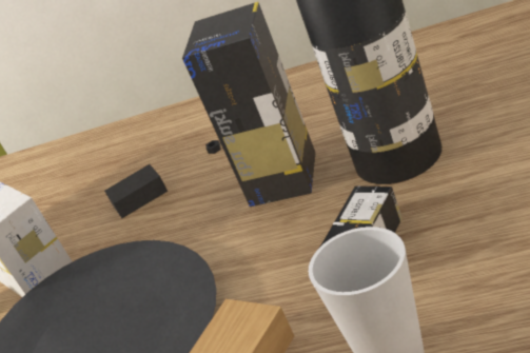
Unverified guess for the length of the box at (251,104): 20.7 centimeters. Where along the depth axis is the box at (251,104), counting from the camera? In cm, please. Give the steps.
Physical size ≈ 19.6 cm
Edge pixels: (214, 15), (284, 198)
Size in the image = √((284 − 214)² + (198 − 15)²) = 196 px
Focal length ≈ 870 px
Depth = focal length × physical size / size in the image = 870 × 19.6 / 196 = 87.0 cm
